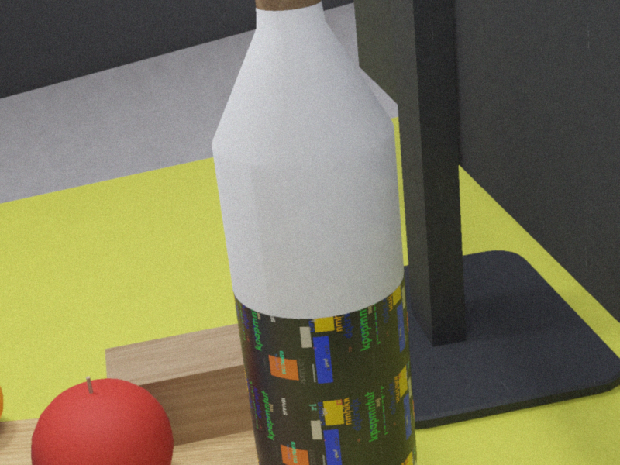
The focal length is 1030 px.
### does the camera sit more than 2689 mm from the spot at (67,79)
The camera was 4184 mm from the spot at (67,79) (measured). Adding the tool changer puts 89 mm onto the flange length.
yes

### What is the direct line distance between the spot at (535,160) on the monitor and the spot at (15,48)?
I get 3734 mm.

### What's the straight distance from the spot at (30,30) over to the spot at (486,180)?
It comes to 3662 mm.

